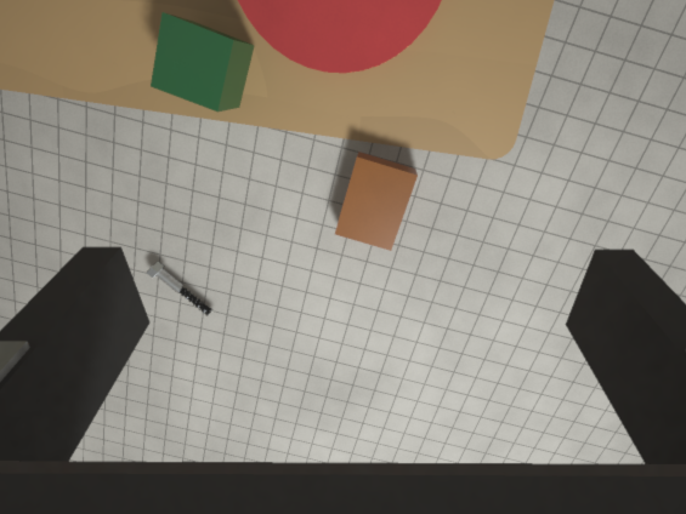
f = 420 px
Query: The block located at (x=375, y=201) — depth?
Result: 0.216 m
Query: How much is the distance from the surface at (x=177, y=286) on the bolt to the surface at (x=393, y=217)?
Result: 0.139 m
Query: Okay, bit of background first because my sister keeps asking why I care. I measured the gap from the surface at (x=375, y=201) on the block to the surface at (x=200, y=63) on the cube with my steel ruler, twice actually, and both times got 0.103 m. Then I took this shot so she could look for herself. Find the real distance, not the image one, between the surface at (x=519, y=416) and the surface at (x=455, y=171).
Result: 0.179 m
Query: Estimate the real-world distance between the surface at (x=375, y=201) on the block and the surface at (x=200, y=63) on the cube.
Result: 0.103 m
